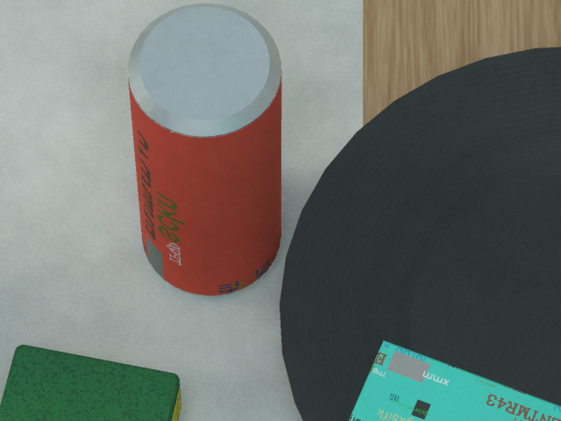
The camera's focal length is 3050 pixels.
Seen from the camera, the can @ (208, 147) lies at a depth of 104.5 cm.
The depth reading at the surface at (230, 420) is 113.1 cm.
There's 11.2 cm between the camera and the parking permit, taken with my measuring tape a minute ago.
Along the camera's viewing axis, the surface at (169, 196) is 108.4 cm out.
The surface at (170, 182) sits 107.5 cm from the camera.
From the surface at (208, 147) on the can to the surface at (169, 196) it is 4.5 cm.
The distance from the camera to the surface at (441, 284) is 115.1 cm.
